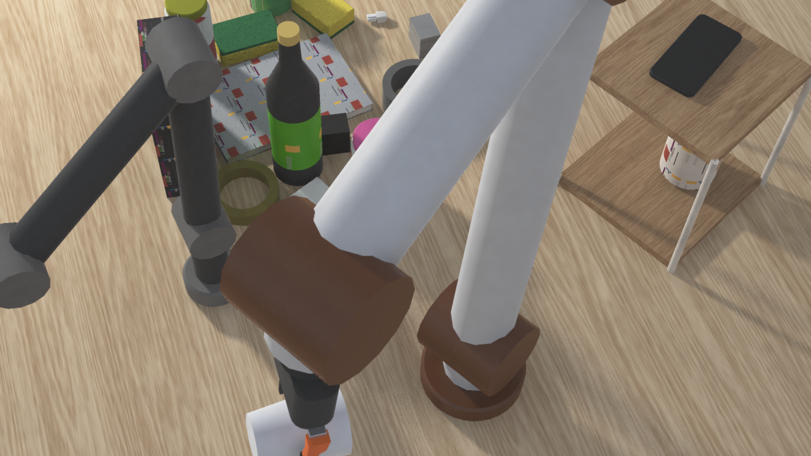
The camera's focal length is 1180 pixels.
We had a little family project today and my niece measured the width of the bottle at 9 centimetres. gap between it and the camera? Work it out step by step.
Real span = 9.0 cm (given)
Edge pixels: (266, 105), (319, 101)
Span in the image = √((319 − 266)² + (105 − 101)²) = 53 px
Distance from the camera = focal length × real span / span in the image = 1180 × 9.0 / 53 = 200.4 cm
